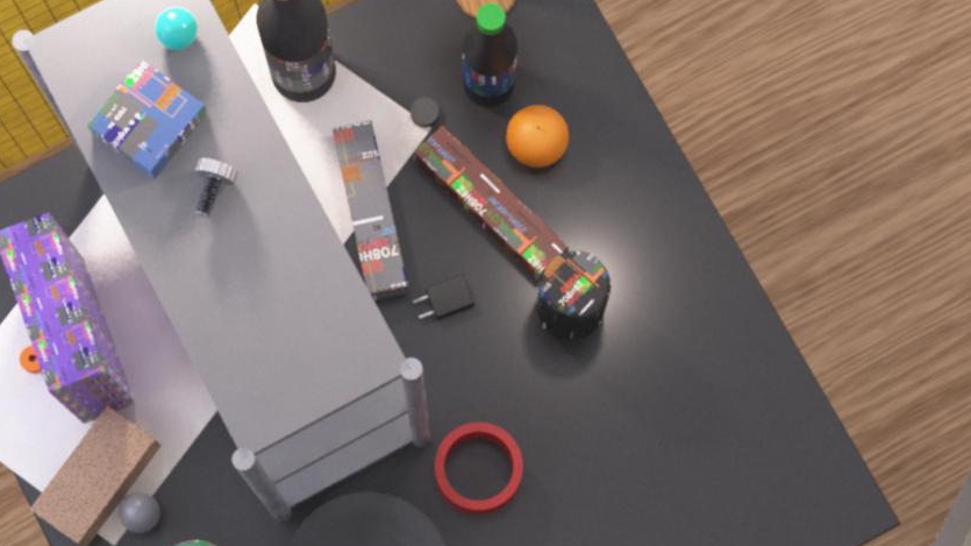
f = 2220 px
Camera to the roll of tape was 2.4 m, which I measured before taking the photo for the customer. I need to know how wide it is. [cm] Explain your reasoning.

Distance ≈ 240.0 cm, as given
Edges: (435, 468), (522, 468)
Apparent size = 522 − 435 = 87 px
True size = distance × apparent size / focal length = 240.0 × 87 / 2220 = 9.4 cm
